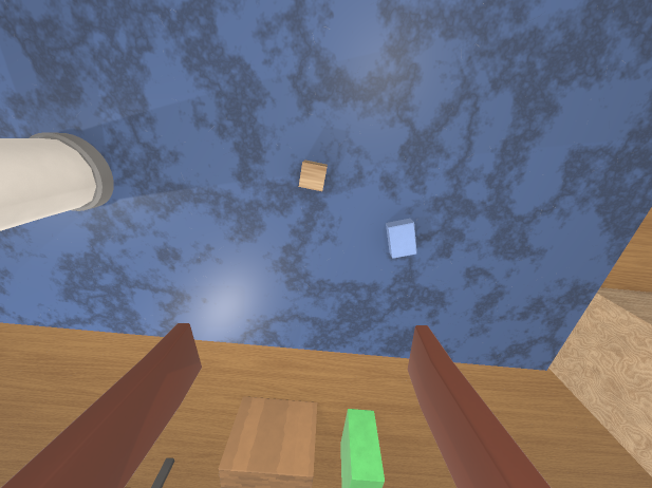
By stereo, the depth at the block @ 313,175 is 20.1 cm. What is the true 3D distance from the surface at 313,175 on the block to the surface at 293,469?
Straight line: 109 cm.
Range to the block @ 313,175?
20.1 cm.
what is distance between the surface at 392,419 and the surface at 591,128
Straight line: 130.9 cm.
